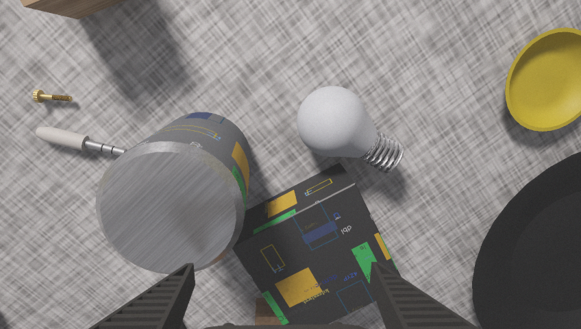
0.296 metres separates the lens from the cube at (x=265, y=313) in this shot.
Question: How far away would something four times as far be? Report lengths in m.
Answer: 1.184 metres.

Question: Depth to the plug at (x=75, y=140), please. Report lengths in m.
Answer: Roughly 0.25 metres.

